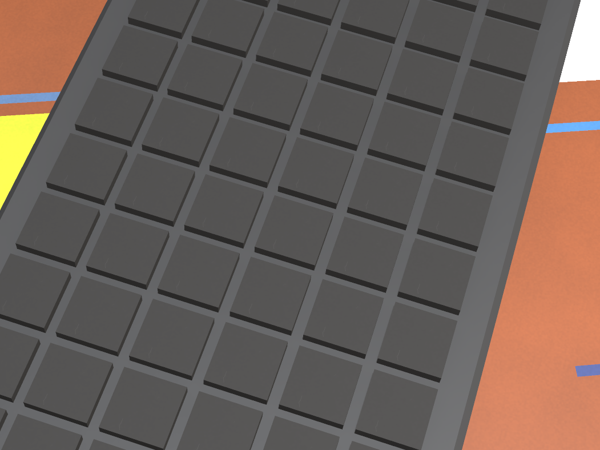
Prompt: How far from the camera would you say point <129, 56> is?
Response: 33.4 cm

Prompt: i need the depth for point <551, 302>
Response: 32.4 cm

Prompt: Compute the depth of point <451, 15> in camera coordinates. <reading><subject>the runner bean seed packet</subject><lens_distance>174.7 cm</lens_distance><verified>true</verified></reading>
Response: 34.7 cm

